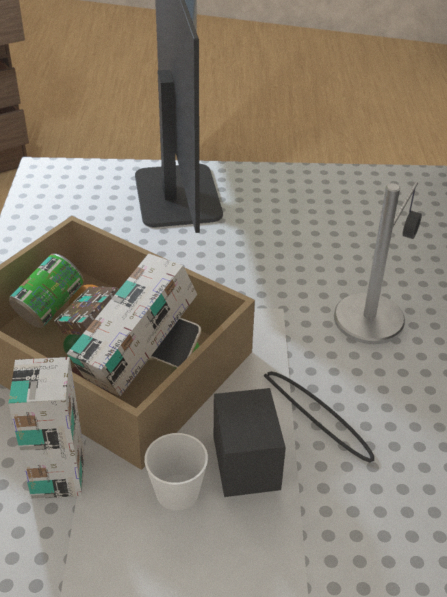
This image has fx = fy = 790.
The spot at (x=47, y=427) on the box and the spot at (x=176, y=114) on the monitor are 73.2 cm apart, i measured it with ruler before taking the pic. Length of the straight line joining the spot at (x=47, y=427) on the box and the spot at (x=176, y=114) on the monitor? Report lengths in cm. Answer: 73.2 cm.
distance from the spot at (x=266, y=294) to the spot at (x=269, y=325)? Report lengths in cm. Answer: Roughly 8.5 cm.
